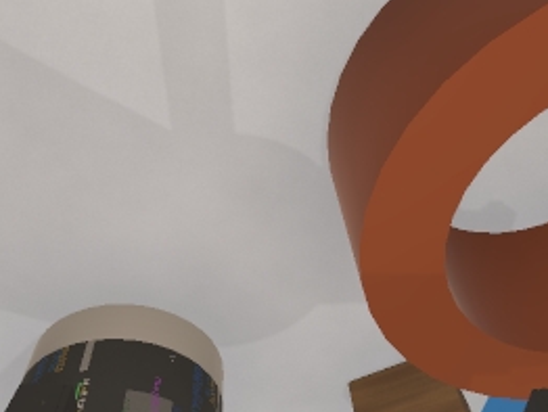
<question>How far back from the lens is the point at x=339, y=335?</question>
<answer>20.4 cm</answer>
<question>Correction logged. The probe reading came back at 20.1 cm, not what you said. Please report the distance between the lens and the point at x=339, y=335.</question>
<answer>20.1 cm</answer>
